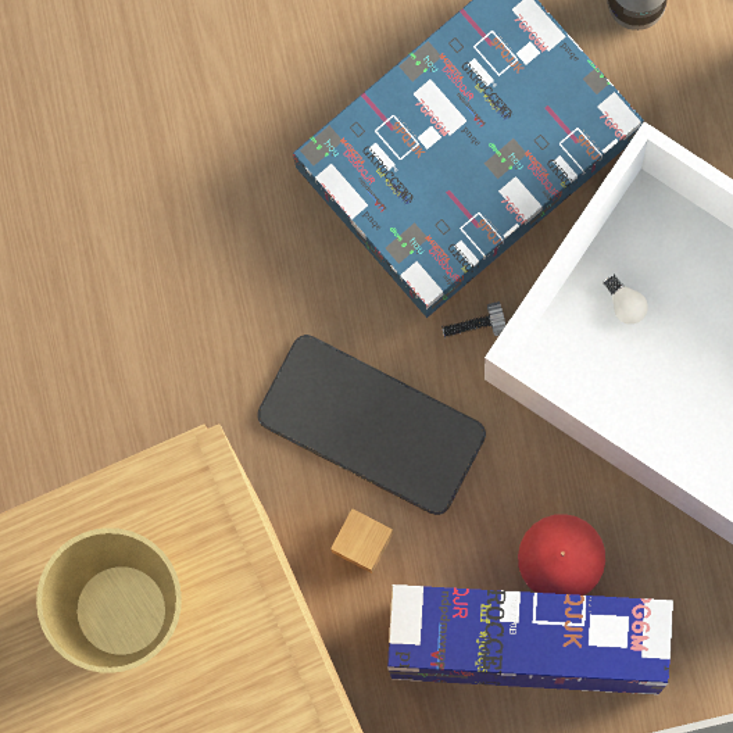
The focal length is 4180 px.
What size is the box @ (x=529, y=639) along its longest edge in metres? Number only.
0.19
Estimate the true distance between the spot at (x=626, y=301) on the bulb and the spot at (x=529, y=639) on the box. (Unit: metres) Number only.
0.29
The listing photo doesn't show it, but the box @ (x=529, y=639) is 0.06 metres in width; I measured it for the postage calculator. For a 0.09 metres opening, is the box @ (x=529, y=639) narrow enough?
yes
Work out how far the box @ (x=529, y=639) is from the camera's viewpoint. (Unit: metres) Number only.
2.7
